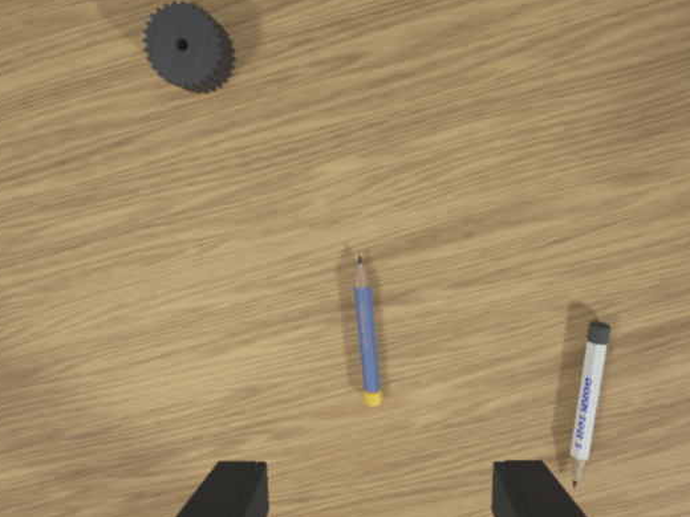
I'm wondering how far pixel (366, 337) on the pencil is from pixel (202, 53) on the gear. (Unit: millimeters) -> 157 mm
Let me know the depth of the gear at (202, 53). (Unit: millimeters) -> 217 mm
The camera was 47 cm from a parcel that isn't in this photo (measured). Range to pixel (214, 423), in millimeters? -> 277 mm
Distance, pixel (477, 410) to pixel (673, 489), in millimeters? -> 133 mm
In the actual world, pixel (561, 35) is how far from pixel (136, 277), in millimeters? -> 251 mm
